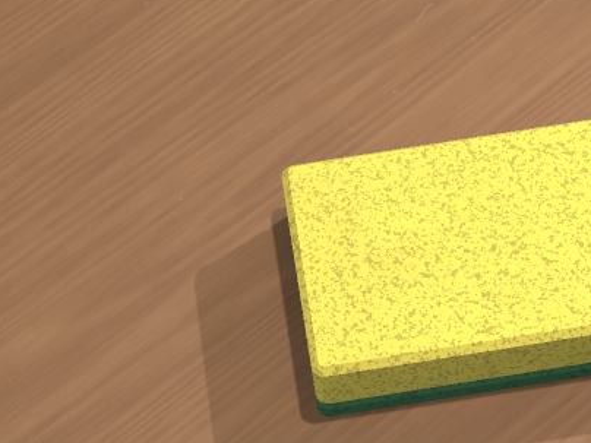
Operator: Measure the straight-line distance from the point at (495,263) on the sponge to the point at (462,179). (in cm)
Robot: Roughly 3 centimeters.
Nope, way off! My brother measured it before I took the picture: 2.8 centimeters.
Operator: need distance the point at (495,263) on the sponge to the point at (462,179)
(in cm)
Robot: According to the information above, 2.8 centimeters.
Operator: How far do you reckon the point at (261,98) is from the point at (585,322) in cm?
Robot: Straight line: 12.8 centimeters.
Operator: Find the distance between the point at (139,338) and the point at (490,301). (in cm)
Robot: It comes to 9.5 centimeters.
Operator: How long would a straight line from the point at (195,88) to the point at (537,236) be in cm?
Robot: 12 centimeters
